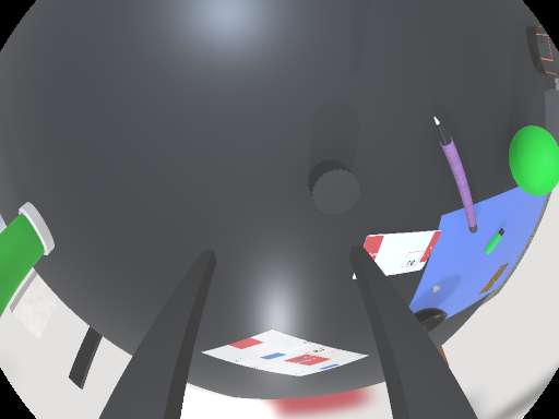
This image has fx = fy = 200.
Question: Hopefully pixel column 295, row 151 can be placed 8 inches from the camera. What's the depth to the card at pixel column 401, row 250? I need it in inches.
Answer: Estimated at 6.1 inches.

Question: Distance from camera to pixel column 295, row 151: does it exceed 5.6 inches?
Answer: No.

